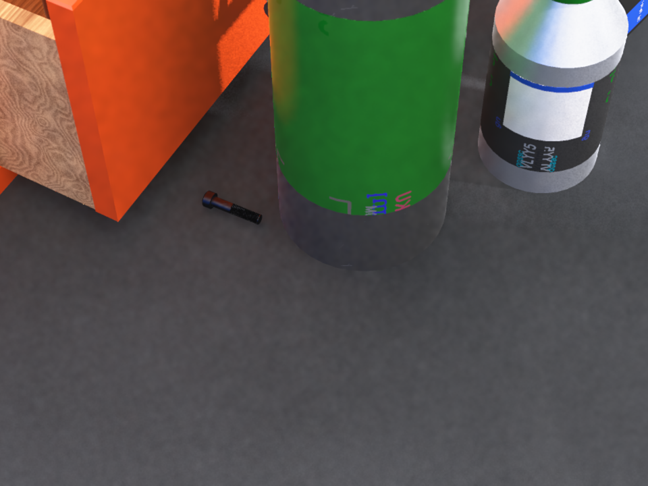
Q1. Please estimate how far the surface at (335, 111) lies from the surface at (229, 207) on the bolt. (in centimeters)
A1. ~11.1 centimeters

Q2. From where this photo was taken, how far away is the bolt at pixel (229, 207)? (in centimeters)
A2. ~59.2 centimeters

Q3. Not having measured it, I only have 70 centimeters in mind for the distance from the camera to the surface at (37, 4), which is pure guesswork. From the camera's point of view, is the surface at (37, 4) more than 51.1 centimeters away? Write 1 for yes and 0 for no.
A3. 1

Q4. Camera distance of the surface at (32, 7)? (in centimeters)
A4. ~65.4 centimeters

